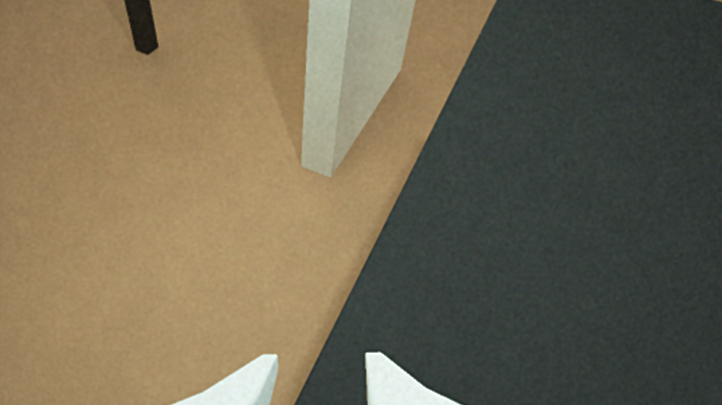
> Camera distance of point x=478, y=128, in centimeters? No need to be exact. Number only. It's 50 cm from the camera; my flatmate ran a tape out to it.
50
